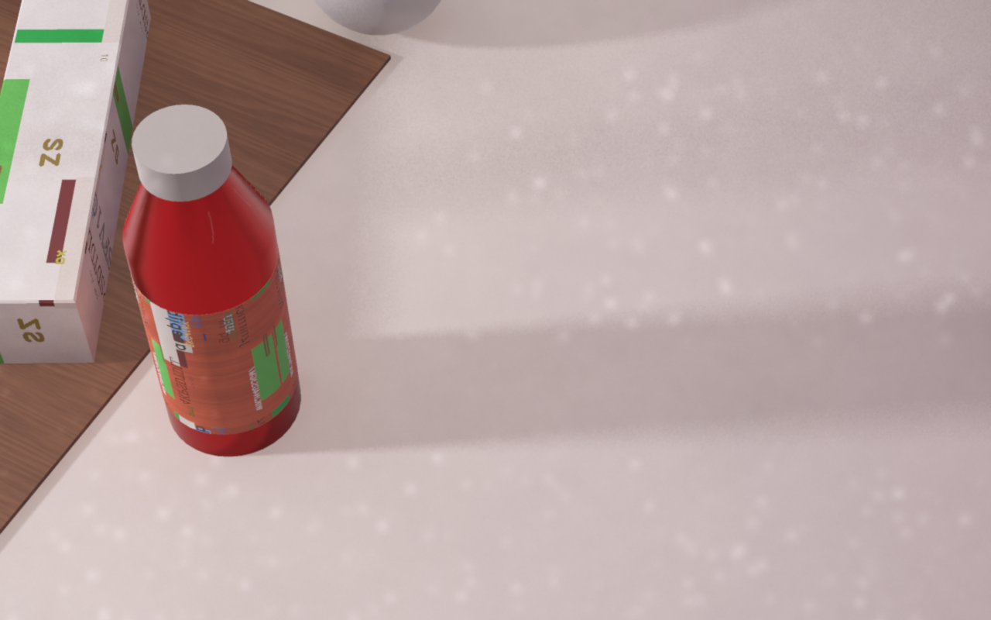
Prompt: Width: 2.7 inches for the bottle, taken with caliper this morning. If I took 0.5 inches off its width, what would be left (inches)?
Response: 2.2 inches.

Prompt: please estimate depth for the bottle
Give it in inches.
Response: About 32 inches.

